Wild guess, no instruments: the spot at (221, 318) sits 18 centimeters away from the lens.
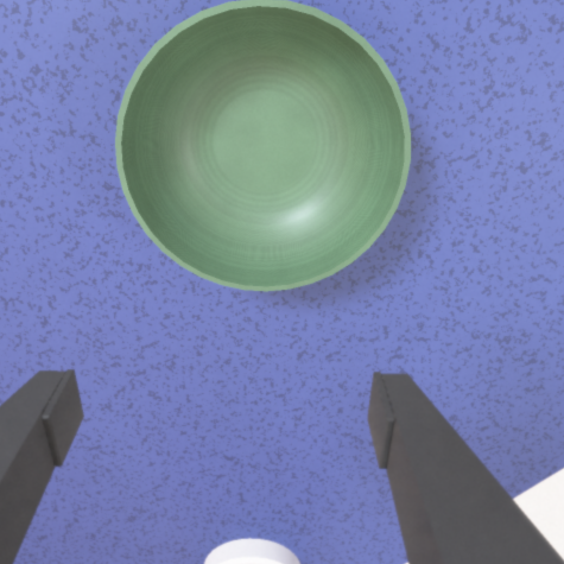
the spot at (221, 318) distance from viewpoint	34 centimeters
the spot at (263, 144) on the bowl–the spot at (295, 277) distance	8 centimeters
